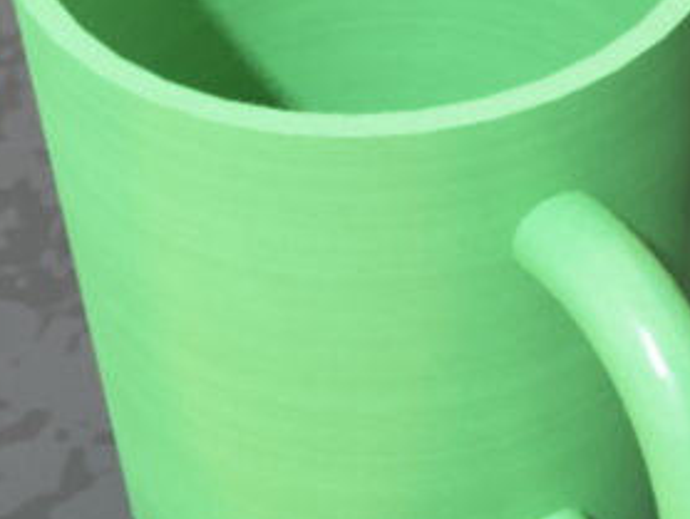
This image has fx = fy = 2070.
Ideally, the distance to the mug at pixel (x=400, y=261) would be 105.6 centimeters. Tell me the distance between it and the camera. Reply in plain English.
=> It's 20.7 centimeters away.
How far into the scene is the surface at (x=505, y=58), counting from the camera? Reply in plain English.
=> 28.1 centimeters, roughly.
